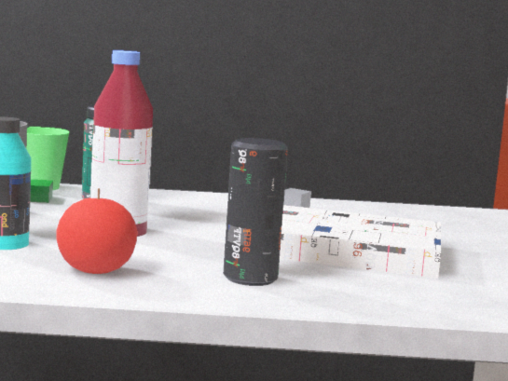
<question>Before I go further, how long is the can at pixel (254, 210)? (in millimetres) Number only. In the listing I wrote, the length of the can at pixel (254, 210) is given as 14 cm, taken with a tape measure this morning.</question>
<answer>140</answer>
